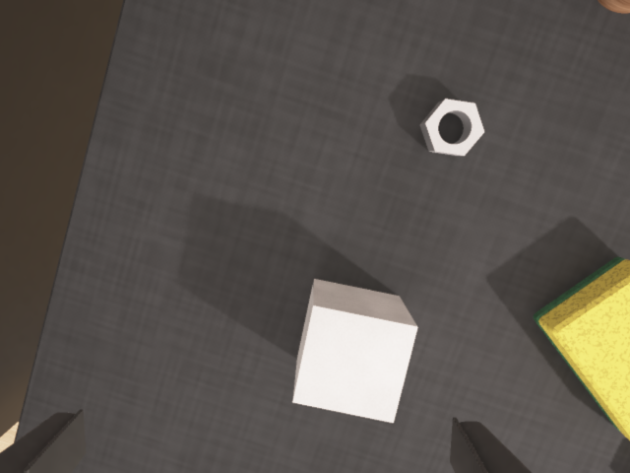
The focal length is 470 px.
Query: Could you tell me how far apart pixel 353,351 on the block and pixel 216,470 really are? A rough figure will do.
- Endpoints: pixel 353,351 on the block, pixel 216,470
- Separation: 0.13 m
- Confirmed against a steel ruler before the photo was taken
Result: 0.13 m
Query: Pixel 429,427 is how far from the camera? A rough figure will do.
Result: 0.27 m
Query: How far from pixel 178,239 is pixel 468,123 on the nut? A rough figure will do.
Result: 0.16 m
